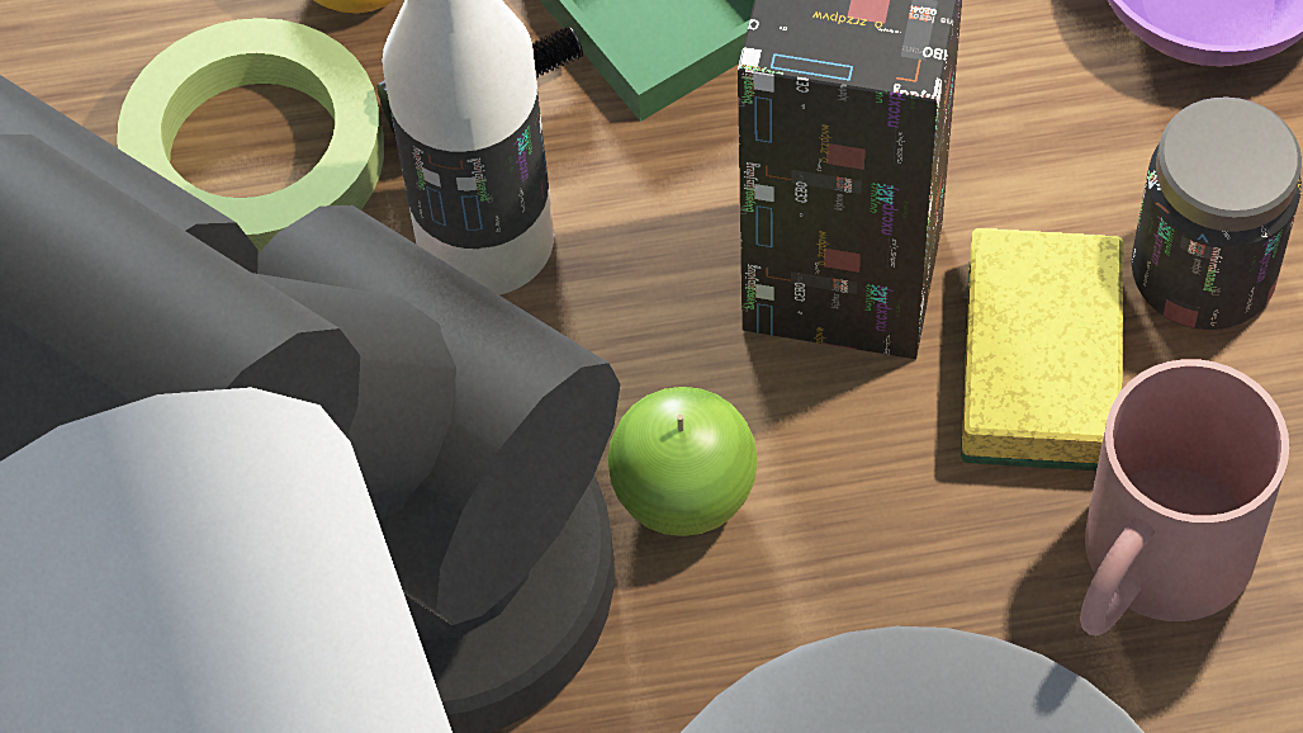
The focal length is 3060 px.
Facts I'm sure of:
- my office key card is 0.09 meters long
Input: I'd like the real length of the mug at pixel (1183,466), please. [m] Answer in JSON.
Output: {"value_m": 0.11}
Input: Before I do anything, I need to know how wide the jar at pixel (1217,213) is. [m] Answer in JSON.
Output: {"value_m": 0.06}
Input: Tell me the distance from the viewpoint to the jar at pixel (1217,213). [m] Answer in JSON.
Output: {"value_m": 1.24}
